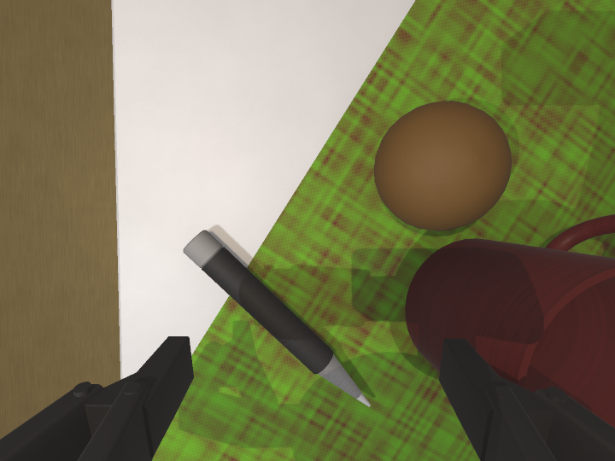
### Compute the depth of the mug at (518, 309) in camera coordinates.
5 inches

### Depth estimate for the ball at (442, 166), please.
5.8 inches

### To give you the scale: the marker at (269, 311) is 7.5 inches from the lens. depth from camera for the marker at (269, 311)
7.5 inches

